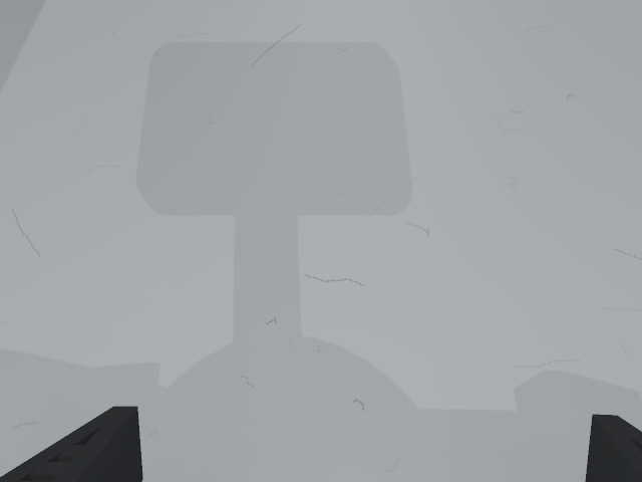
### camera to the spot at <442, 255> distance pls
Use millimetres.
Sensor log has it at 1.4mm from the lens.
I think there's been a mix-up: it looks like 188mm, not 1.4mm.

